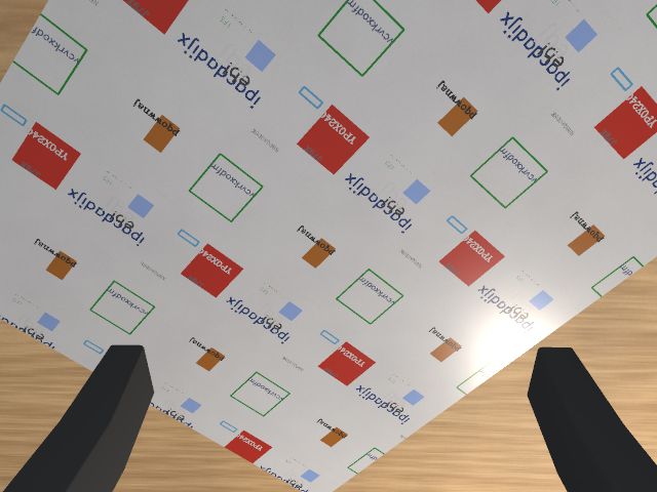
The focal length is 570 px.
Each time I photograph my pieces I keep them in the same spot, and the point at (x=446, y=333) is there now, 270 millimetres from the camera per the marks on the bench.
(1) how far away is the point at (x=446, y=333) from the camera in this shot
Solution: 270 millimetres
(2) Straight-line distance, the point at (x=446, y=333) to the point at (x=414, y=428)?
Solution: 65 millimetres
